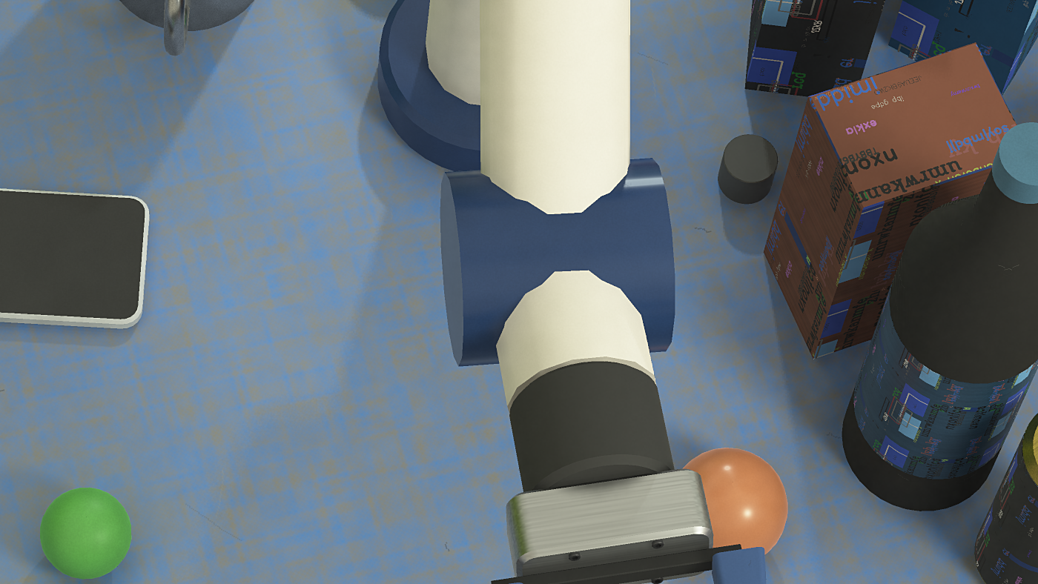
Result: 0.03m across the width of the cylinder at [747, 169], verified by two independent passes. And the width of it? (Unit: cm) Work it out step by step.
Actual size ≈ 3.0 cm (given)
There's nothing to calculate: the width is 3.0 cm.
